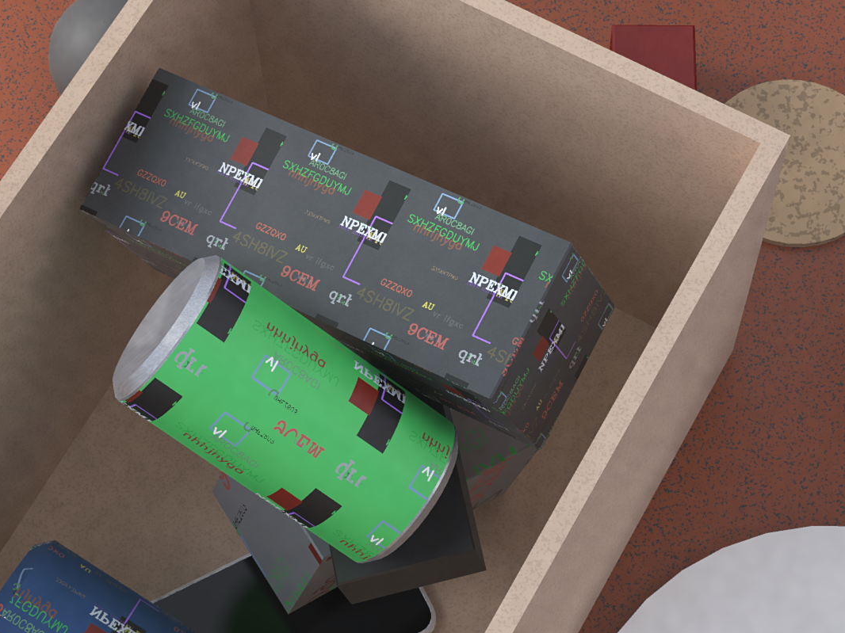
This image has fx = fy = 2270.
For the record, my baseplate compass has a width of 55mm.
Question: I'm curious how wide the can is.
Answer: 65mm.

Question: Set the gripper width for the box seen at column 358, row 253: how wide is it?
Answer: 69mm.

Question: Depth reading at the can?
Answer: 838mm.

